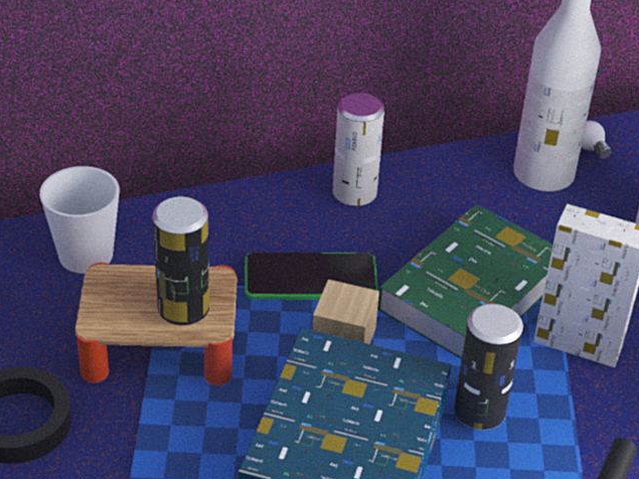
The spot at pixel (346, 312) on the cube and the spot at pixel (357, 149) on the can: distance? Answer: ~0.24 meters
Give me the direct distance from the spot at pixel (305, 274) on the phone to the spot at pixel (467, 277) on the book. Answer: ~0.18 meters
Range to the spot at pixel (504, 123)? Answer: ~1.99 meters
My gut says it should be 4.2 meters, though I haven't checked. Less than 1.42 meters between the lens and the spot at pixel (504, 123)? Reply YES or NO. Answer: NO
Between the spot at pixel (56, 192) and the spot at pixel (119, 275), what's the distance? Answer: ~0.14 meters
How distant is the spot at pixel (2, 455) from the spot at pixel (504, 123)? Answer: ~0.93 meters
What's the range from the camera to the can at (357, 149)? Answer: ~1.6 meters
